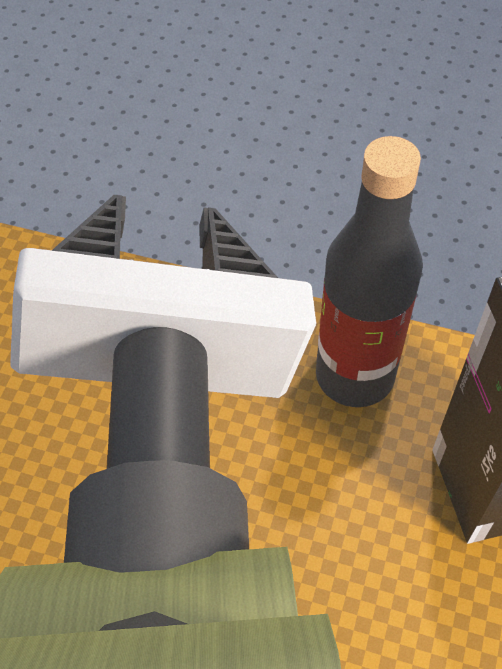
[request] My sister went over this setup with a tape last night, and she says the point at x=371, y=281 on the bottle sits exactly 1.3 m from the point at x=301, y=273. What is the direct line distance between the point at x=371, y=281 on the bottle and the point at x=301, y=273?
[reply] 1.3 m.
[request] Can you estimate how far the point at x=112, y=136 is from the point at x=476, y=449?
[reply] 1.646 m.
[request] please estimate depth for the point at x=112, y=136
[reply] 2.034 m.
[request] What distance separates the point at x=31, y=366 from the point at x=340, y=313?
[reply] 0.228 m.
